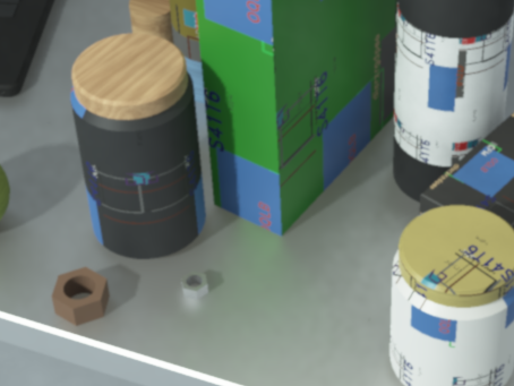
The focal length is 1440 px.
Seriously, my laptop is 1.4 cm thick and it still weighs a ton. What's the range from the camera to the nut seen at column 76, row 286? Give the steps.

Physical size ≈ 3.7 cm
Endpoints: (53, 305), (108, 286)
Apparent size = √((108 - 53)² + (305 - 286)²) = 58 px
Distance = focal length · physical size / apparent size = 1440 · 3.7 / 58 = 91.9 cm
